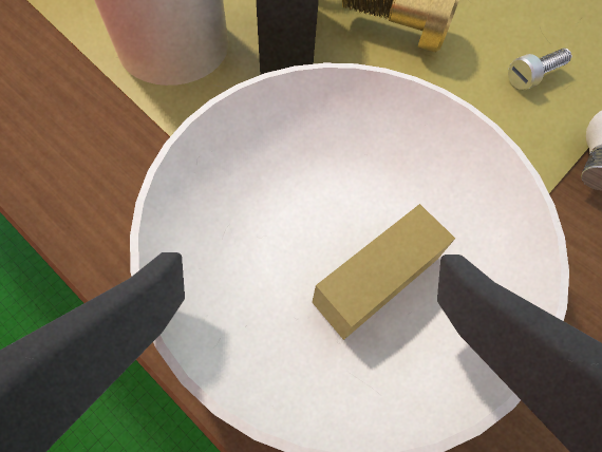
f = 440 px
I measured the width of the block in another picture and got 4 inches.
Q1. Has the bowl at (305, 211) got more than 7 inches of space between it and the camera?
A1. Yes.

